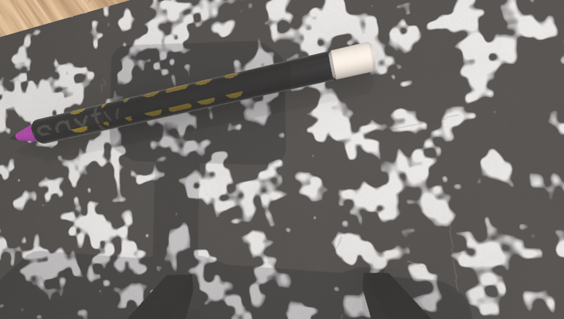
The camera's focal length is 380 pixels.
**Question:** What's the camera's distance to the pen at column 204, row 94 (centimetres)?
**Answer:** 12.5

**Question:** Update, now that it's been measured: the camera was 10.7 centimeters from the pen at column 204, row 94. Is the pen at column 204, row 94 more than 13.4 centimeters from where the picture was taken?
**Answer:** no

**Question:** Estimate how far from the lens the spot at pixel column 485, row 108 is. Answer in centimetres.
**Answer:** 10

